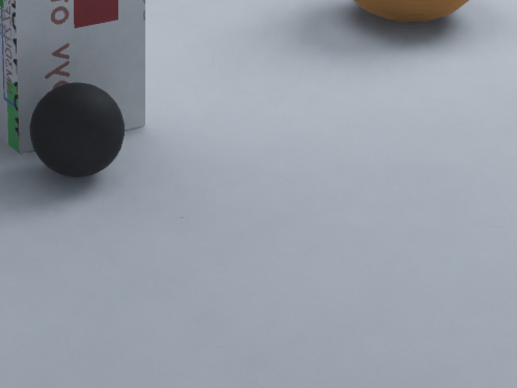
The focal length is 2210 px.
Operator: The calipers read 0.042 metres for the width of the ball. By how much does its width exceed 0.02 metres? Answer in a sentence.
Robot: That comes to 0.022 metres.
